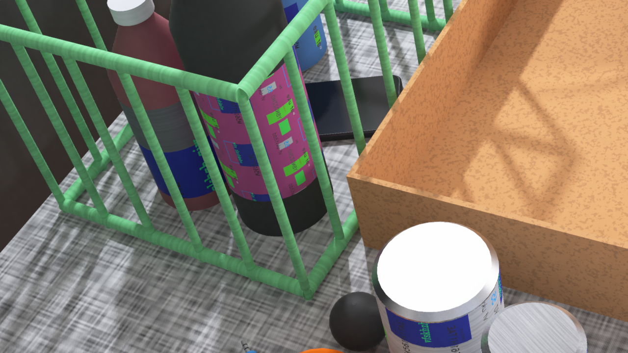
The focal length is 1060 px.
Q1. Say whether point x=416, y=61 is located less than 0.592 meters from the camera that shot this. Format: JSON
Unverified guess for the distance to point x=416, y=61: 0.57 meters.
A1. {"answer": false}

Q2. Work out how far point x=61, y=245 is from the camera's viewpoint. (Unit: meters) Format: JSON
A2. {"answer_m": 0.84}

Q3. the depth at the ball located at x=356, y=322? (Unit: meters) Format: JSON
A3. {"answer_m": 0.686}

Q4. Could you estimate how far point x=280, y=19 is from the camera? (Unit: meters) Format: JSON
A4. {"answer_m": 0.688}

